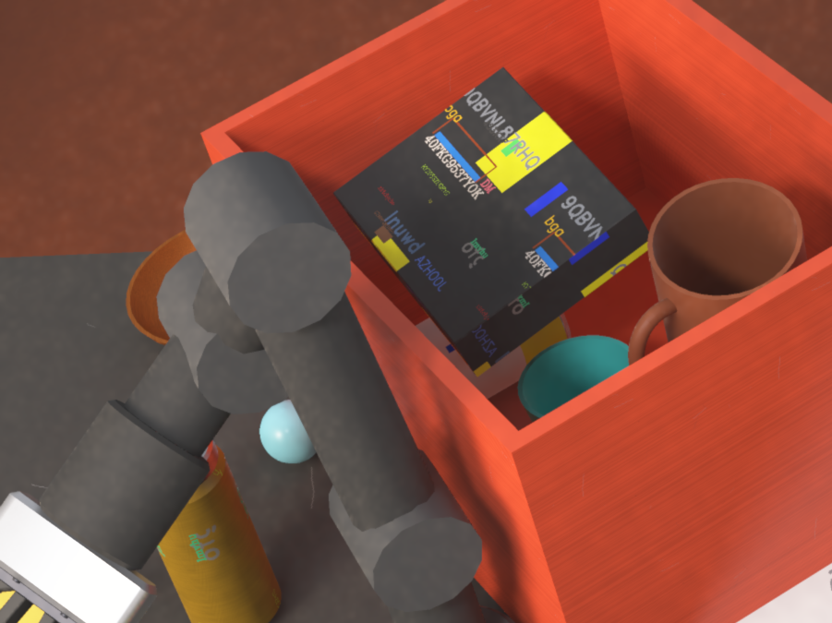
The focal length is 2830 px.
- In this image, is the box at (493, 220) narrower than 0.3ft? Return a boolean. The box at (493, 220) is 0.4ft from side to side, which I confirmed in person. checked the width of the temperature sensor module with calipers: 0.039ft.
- False
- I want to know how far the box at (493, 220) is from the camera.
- 5.1ft
